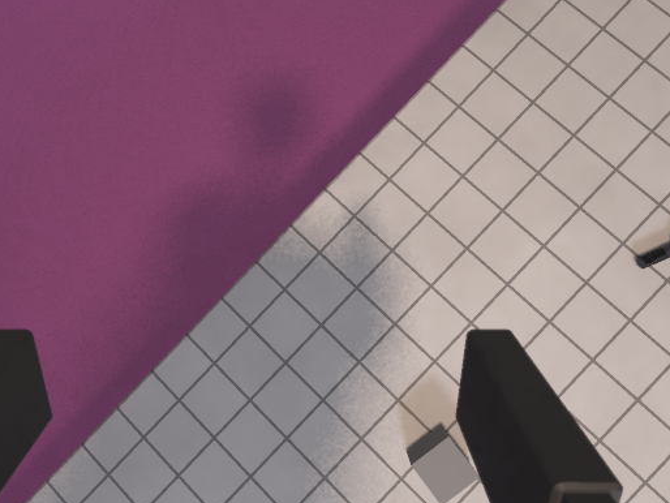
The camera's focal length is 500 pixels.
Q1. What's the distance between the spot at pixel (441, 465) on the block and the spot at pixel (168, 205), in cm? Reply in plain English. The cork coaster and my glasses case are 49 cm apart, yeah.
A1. Straight line: 106.5cm.

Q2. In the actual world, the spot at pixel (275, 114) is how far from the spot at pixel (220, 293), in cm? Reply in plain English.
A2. Roughly 46.5cm in a straight line.

